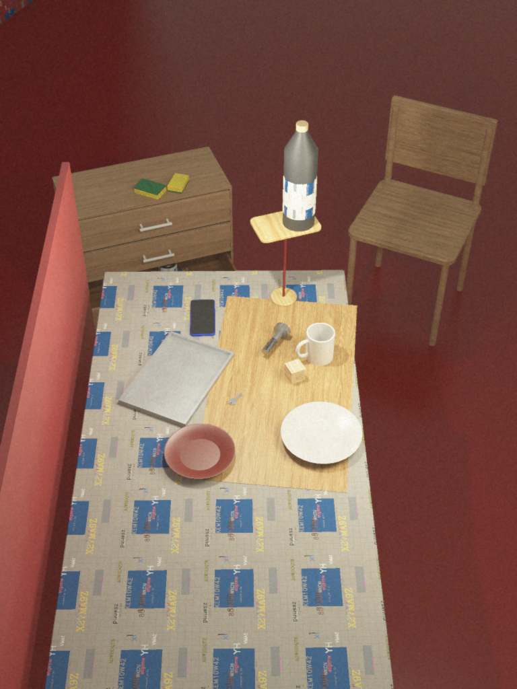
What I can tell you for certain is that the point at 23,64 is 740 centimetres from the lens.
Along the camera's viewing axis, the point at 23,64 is 740 centimetres out.
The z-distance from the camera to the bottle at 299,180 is 332 centimetres.
